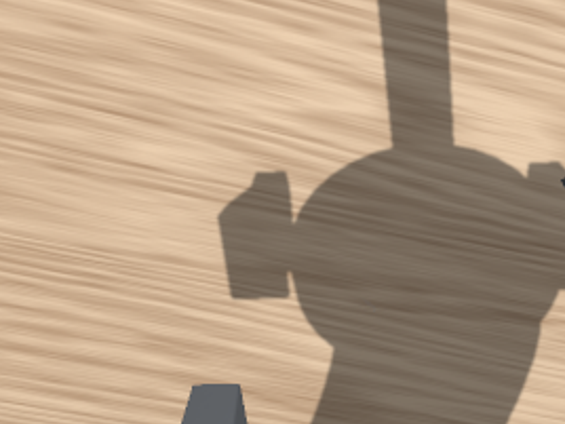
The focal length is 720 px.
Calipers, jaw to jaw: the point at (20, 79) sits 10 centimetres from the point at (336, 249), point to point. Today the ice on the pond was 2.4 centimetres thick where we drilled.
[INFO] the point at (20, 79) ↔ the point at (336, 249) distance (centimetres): 10
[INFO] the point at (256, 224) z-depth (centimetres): 22
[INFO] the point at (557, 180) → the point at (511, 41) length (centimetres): 5
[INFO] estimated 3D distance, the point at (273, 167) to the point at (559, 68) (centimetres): 8
